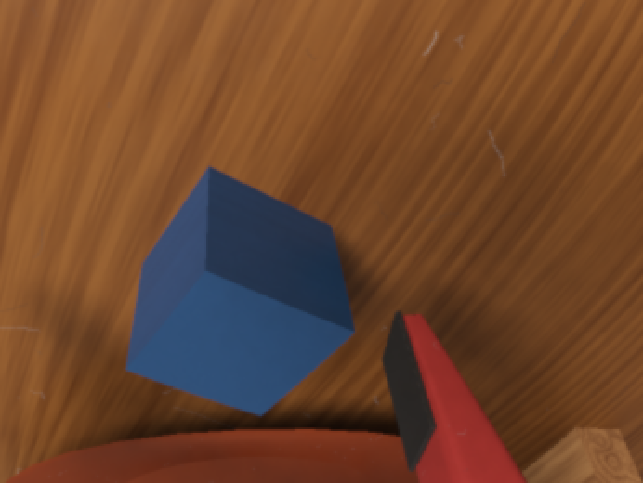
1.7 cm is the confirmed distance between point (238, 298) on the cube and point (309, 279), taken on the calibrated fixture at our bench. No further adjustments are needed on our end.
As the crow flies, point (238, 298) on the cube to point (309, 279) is 1.7 cm.
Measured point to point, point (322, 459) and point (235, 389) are 9 cm apart.
